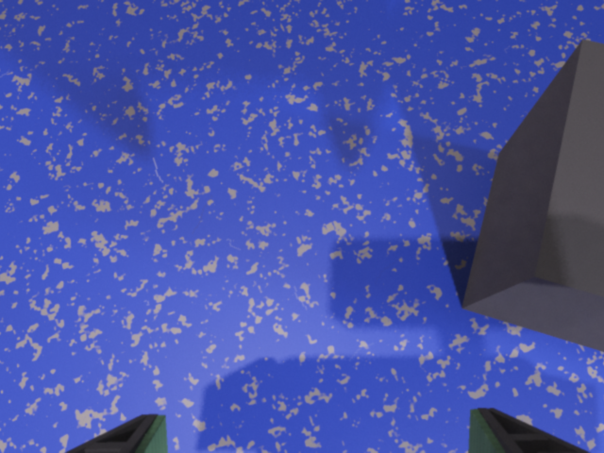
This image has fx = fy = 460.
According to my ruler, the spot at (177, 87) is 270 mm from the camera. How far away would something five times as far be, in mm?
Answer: 1350
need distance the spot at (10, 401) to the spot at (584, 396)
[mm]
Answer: 272
